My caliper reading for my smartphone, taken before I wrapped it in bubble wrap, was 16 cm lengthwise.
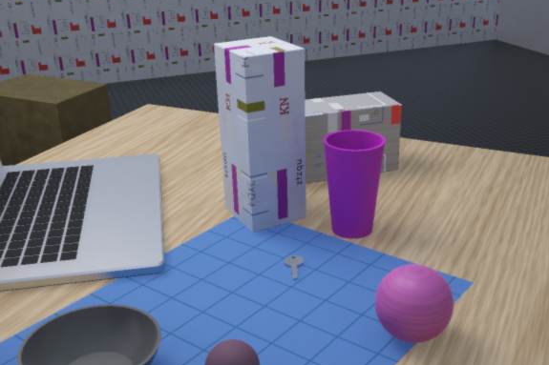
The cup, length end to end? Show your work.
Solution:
Depth ≈ 75.5 cm
Edge pixels: (340, 236), (356, 129)
Size in the image = sqrt((356 - 340)^2 + (236 - 129)^2) = 108 px
Focal length ≈ 680 px
Actual size = depth * size in the image / focal length = 75.5 * 108 / 680 = 12.0 cm
